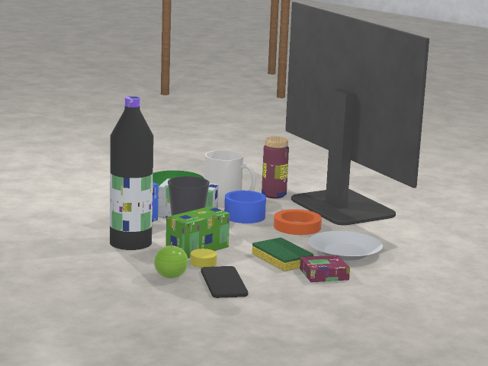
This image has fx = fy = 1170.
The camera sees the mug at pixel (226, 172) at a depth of 8.8 ft.
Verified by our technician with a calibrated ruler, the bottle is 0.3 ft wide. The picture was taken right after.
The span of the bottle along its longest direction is 1.1 ft.
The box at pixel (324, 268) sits 7.9 ft from the camera.
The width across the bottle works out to 0.3 ft.
